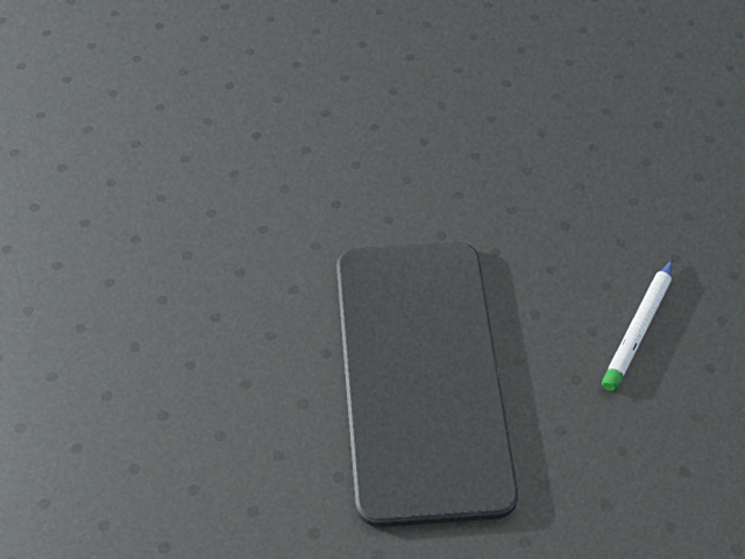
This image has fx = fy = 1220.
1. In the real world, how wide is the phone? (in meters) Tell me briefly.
For the phone, the width is 0.08 meters.
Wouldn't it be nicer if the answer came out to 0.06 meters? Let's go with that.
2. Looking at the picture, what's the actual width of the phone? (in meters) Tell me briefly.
The width across the phone works out to 0.08 meters.
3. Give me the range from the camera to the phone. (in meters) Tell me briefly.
The range from the camera to the phone is 0.6 meters.
